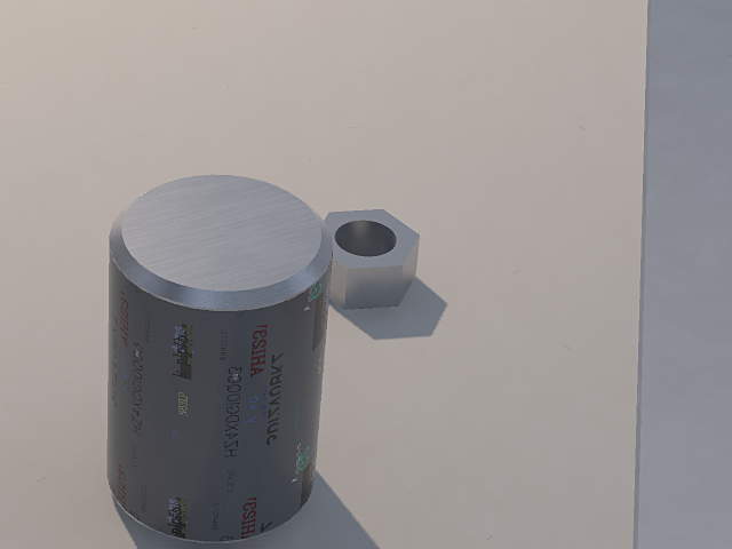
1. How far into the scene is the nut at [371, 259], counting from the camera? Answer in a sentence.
In camera coordinates, the nut at [371, 259] has a depth of 919 mm.
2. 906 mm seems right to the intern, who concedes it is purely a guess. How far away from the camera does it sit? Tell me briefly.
The camera depth at the nut at [371, 259] is 919 mm.
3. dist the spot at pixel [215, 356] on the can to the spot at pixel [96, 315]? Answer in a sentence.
The straight-line distance between the spot at pixel [215, 356] on the can and the spot at pixel [96, 315] is 164 mm.
